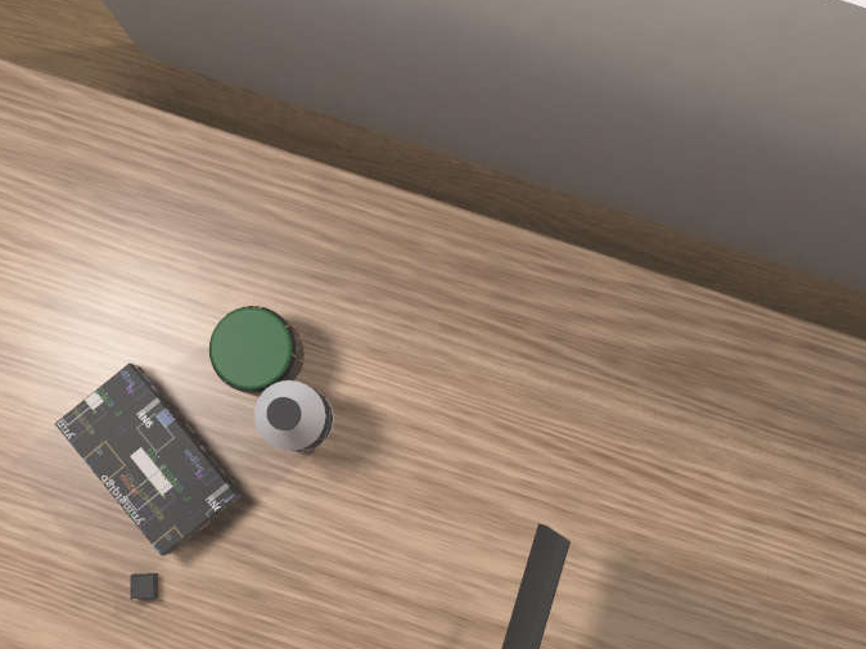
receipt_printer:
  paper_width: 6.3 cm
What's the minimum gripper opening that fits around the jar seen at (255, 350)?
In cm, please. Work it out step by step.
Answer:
Depth ≈ 162.8 cm
Opposite edges: (213, 367), (295, 331)
Size in the image = √((295 − 213)² + (367 − 331)²) = 90 px
Focal length ≈ 1740 px
Actual size = depth × size in the image / focal length = 162.8 × 90 / 1740 = 8.4 cm
